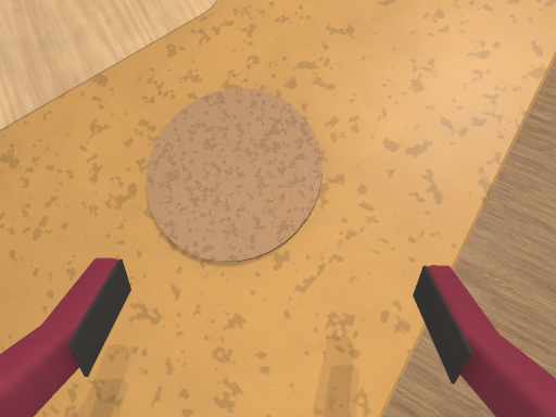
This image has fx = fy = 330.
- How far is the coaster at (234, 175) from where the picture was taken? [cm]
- 18.1 cm, roughly.
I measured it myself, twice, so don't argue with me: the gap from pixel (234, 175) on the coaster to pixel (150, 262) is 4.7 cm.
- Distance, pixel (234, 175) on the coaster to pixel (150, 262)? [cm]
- The answer is 4.7 cm.
